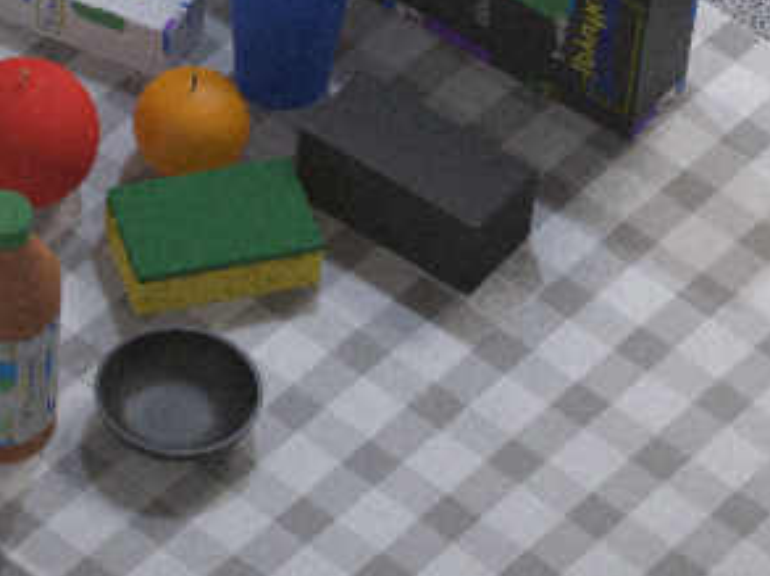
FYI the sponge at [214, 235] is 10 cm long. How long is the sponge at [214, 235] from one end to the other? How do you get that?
Actual size = 10.0 cm (given)
There's nothing to calculate: the length is 10.0 cm.
